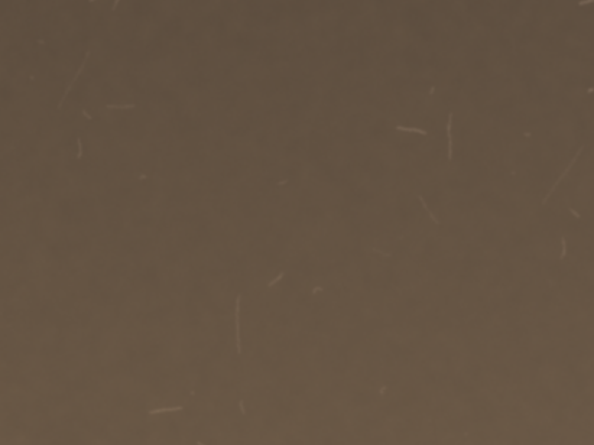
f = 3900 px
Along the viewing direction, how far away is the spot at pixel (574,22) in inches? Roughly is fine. 14 in
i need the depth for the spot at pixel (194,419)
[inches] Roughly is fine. 16 in
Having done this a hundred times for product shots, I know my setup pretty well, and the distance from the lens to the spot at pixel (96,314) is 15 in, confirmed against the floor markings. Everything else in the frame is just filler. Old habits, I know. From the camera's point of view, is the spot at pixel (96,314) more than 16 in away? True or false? false
